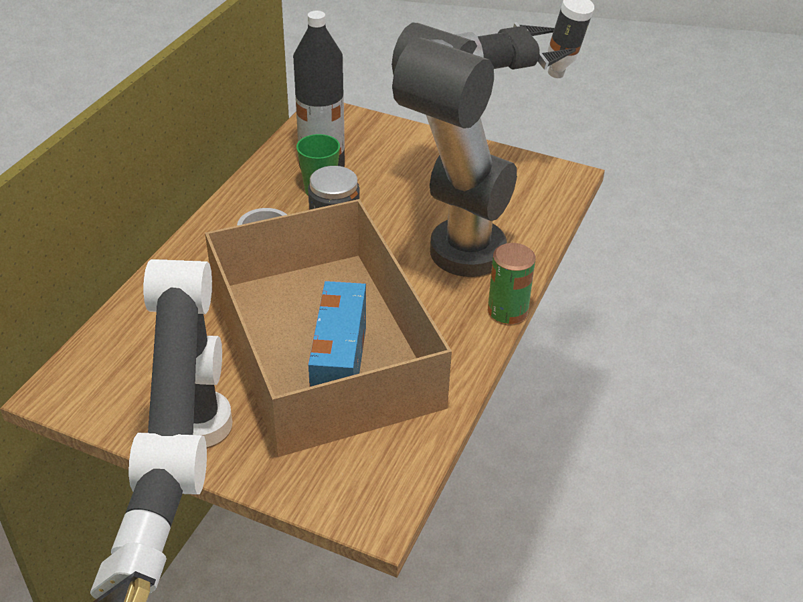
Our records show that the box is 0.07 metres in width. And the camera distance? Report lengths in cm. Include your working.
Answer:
Actual size = 7.0 cm (as stated)
Opposite edges: (314, 331), (364, 338)
Size in pixels = √((364 - 314)² + (338 - 331)²) = 50 px
Focal length ≈ 1020 px
Distance = focal length × actual size / size in pixels = 1020 × 7.0 / 50 = 142.8 cm
